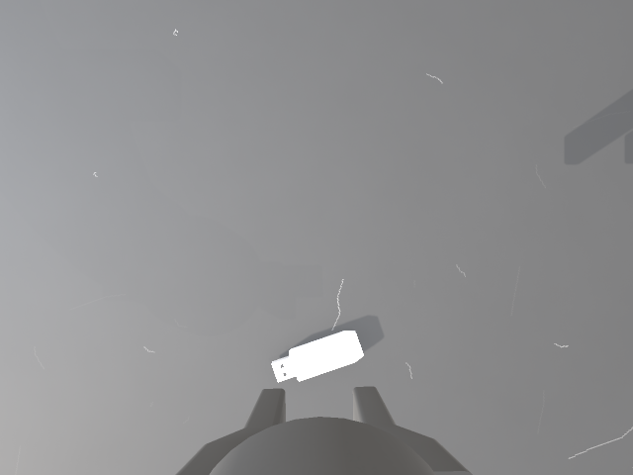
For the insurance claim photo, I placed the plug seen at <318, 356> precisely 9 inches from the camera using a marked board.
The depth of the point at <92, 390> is 9 inches.
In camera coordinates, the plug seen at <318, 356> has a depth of 9 inches.
